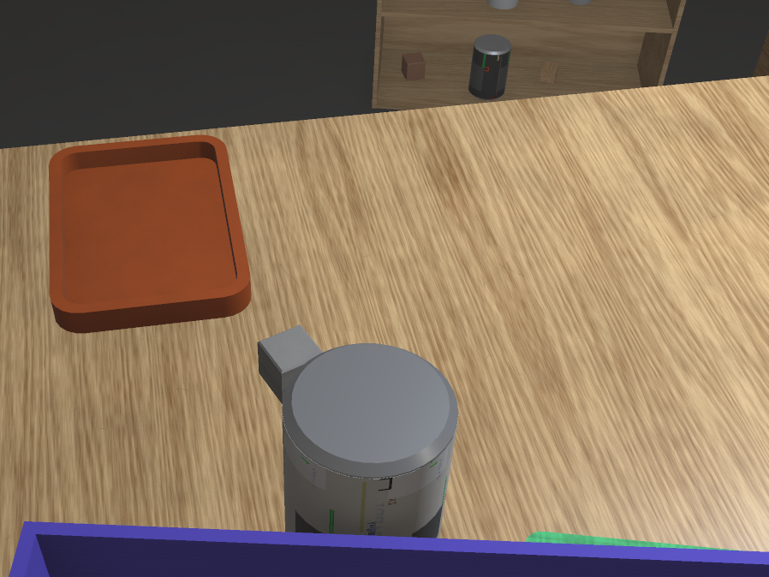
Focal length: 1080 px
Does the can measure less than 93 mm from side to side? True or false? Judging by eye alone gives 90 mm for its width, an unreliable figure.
True.
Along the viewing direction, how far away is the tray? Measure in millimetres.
The tray sits about 684 mm away.
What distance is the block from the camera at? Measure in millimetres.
Somewhere near 580 mm.
